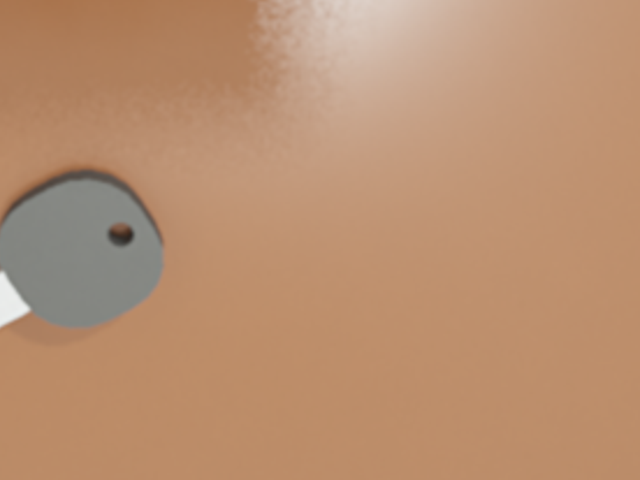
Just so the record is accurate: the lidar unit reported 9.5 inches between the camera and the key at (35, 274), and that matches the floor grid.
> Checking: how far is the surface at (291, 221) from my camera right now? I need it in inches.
9.7
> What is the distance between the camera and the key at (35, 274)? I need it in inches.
9.5
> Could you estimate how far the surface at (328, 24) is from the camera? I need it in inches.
9.1
